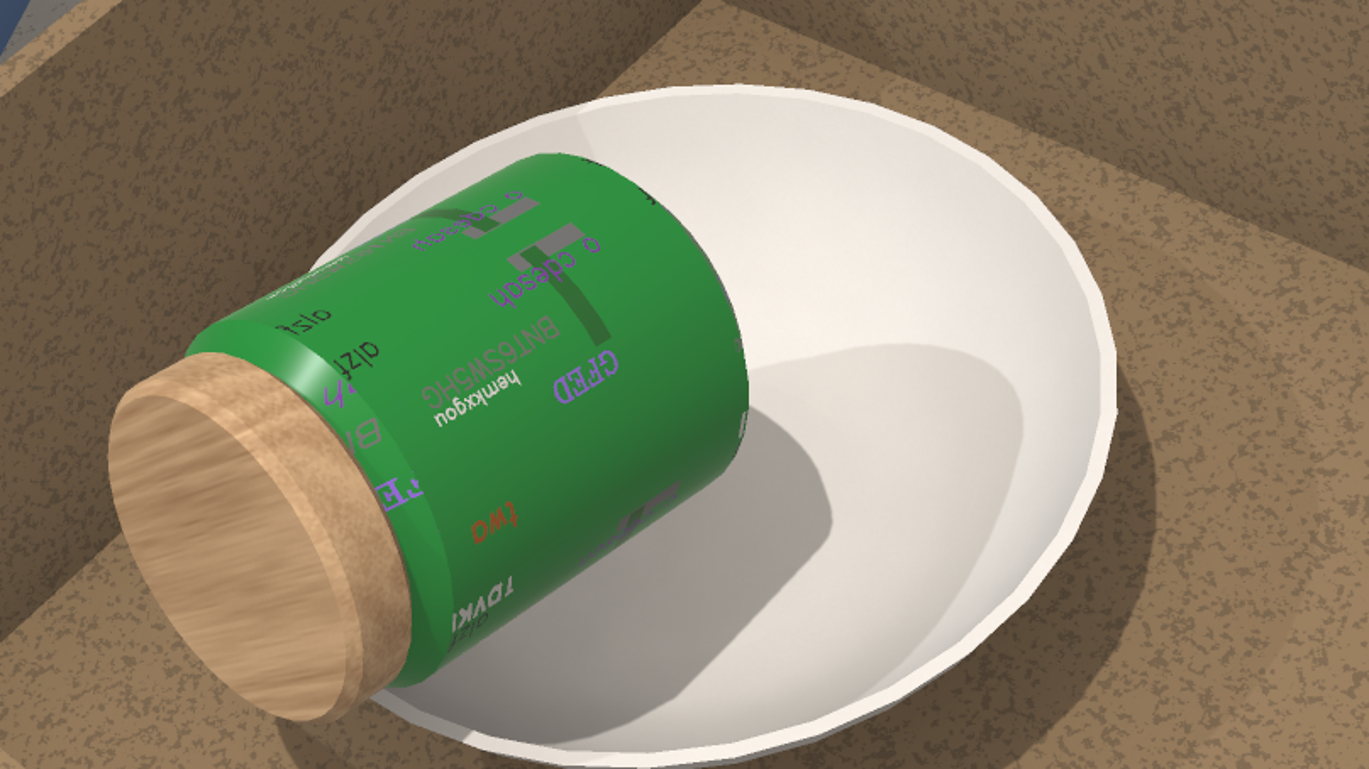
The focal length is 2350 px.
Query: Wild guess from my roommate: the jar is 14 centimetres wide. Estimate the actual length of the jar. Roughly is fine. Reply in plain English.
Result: Estimated 12 centimetres.
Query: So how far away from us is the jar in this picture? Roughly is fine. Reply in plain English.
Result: It's roughly 39 centimetres from the lens.
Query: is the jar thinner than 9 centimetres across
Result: Yes.
